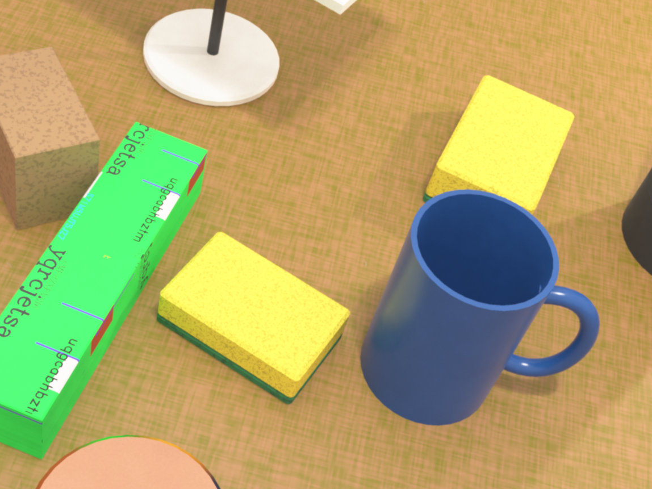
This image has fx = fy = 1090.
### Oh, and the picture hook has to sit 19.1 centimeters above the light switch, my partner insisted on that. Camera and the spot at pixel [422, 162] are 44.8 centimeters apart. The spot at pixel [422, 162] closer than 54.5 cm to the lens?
yes

